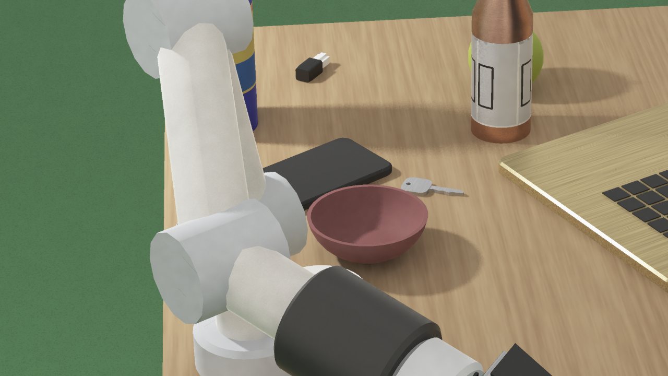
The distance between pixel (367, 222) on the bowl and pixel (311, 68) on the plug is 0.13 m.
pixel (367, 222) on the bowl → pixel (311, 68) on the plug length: 0.13 m
